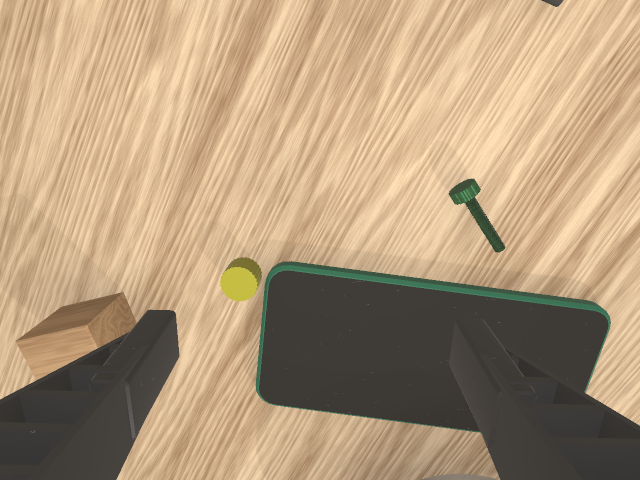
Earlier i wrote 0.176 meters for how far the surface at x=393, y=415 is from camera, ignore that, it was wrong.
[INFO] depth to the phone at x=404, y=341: 0.203 meters
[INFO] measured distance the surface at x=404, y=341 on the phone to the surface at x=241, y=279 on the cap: 0.081 meters
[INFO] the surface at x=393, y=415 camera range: 0.216 meters
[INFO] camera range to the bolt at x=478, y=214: 0.183 meters
